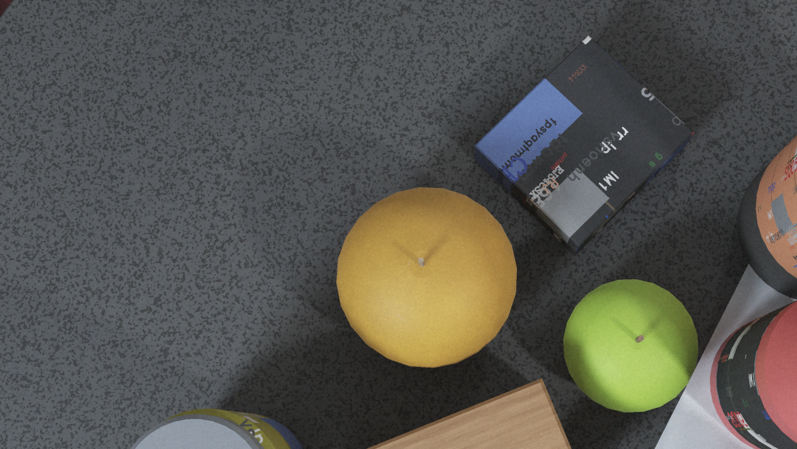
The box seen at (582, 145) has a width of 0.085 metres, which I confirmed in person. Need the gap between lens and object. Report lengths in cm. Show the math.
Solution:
Real size = 8.5 cm, as given
Edge pixels: (521, 204), (641, 84)
Size in pixels = sqrt((641 - 521)^2 + (204 - 84)^2) = 170 px
Focal length: about 1120 px
Distance from the camera = focal length * real size / size in pixels = 1120 * 8.5 / 170 = 56.0 cm
